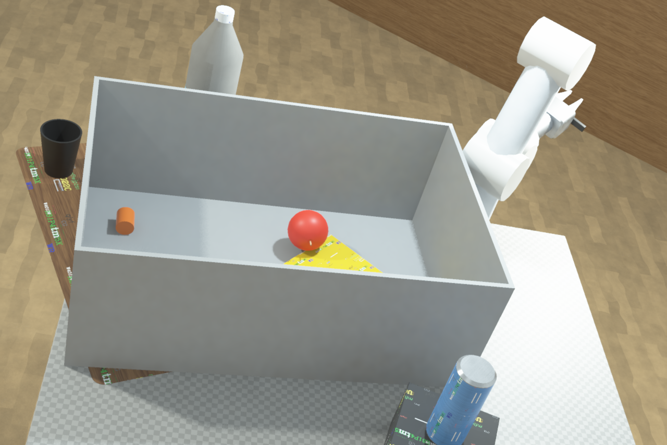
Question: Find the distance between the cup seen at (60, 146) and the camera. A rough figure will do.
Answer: Approximately 154 centimeters.

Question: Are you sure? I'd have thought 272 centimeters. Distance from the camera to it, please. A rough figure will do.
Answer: Approximately 154 centimeters.

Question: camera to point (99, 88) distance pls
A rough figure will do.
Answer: Approximately 146 centimeters.

